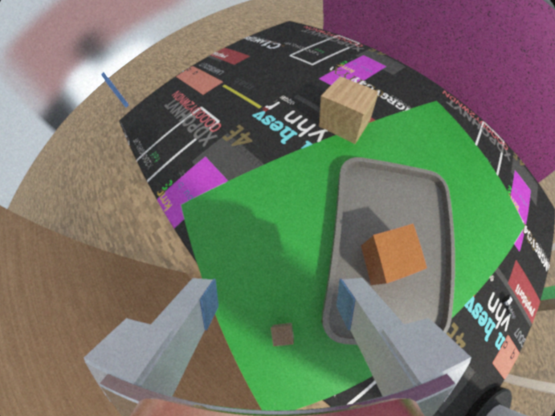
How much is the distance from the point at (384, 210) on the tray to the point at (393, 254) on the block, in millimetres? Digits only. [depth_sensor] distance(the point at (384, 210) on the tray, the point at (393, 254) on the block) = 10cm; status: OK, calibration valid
100
